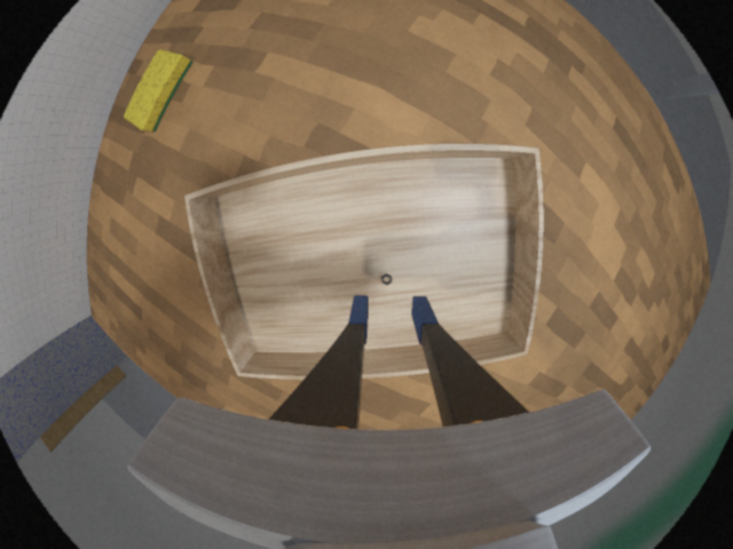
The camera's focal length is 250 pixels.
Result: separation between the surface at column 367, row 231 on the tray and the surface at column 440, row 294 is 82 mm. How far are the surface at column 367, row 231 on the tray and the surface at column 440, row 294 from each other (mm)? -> 82
